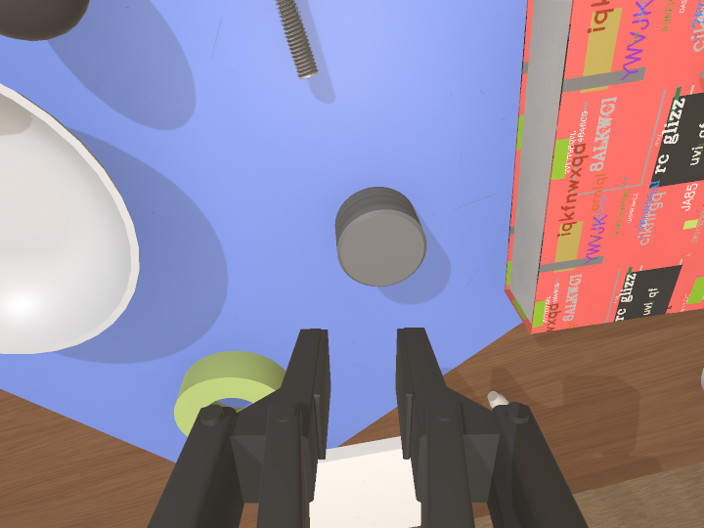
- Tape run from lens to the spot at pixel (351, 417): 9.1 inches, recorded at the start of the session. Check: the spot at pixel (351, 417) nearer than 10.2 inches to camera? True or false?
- True
